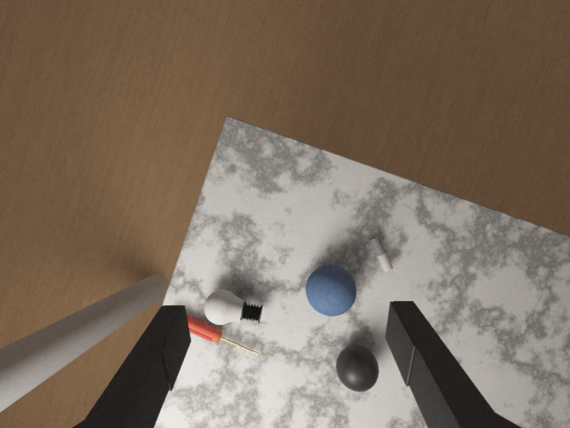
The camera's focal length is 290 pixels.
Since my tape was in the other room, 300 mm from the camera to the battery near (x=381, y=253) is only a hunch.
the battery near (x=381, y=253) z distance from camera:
404 mm
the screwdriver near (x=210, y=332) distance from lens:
396 mm
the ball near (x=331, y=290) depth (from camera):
352 mm
